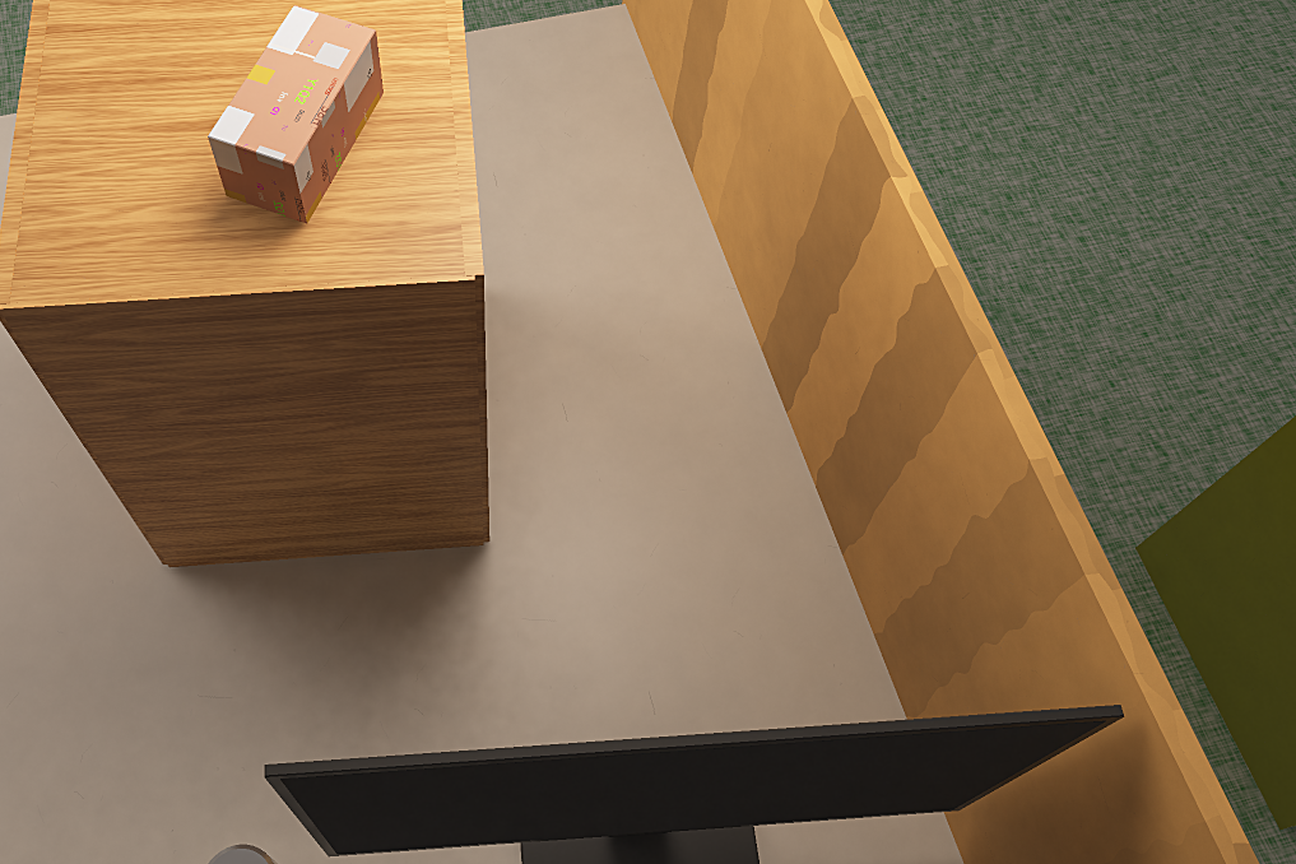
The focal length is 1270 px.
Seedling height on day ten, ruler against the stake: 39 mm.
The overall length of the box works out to 149 mm.
